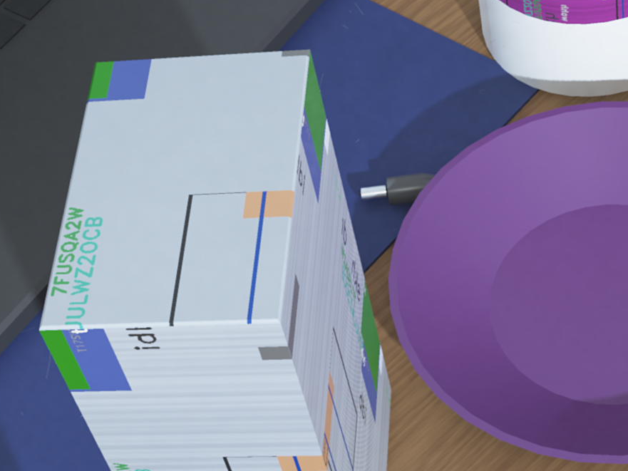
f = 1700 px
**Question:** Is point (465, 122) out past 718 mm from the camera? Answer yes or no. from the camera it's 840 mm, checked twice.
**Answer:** yes

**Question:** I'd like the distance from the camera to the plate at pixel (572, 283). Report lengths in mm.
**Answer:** The camera is 767 mm from the plate at pixel (572, 283).

